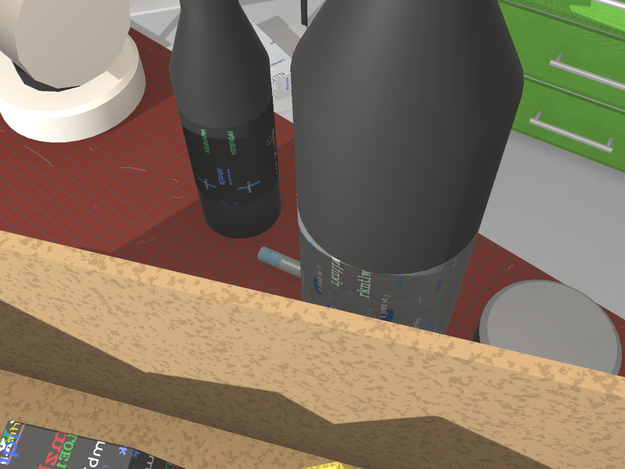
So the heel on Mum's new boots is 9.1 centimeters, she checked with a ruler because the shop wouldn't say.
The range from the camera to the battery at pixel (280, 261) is 47 centimeters.
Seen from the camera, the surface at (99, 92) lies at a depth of 54 centimeters.
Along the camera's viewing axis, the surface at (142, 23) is 169 centimeters out.
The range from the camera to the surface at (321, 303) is 34 centimeters.
